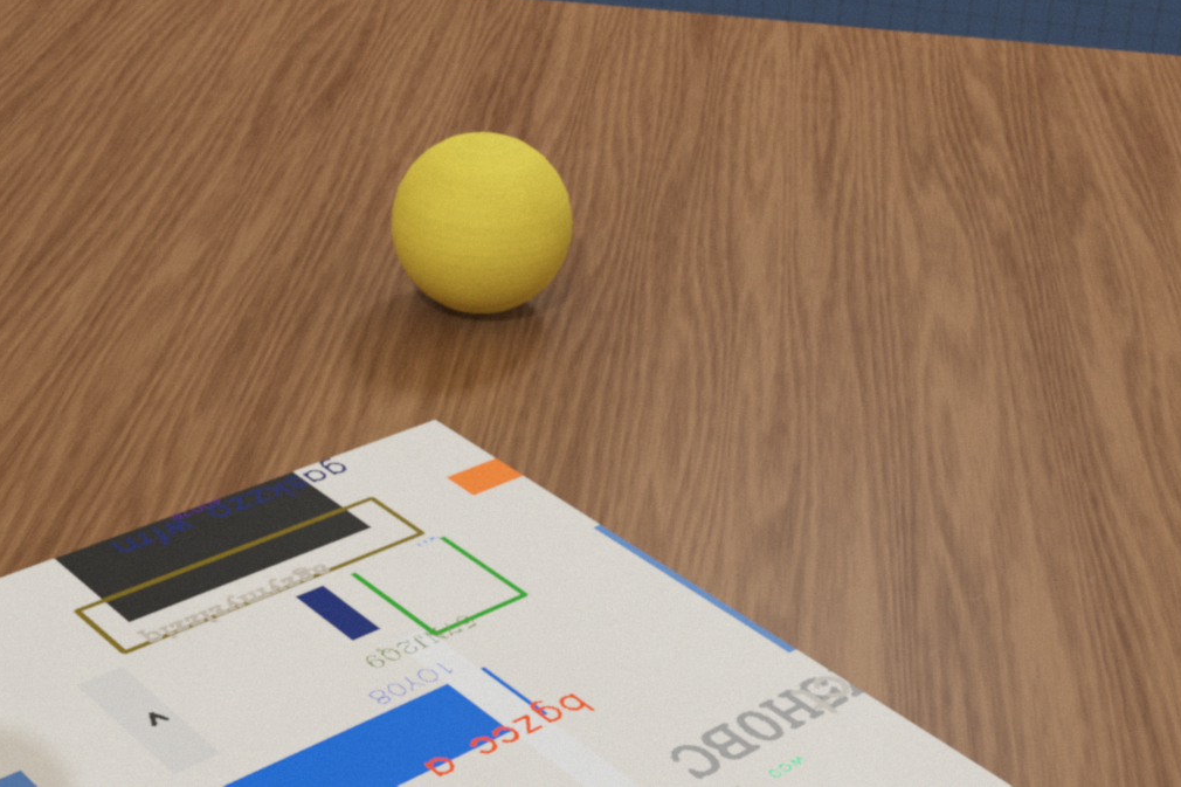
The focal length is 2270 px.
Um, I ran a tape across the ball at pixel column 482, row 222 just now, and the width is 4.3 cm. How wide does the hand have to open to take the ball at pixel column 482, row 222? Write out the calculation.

Real size = 4.3 cm (from the question)
There's nothing to calculate: the width is 4.3 cm.
